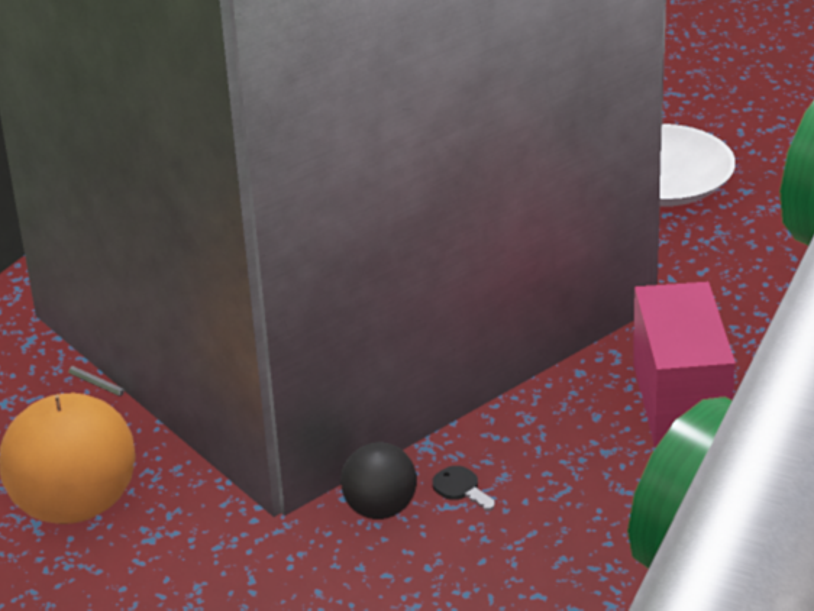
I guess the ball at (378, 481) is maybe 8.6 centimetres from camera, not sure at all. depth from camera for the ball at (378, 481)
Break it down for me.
Actual span ≈ 4.3 cm
Edge pixels: (341, 481), (416, 481)
Apparent span = 416 − 341 = 75 px
Focal length ≈ 1870 px
Distance = focal length × actual span / apparent span = 1870 × 4.3 / 75 = 107.2 cm
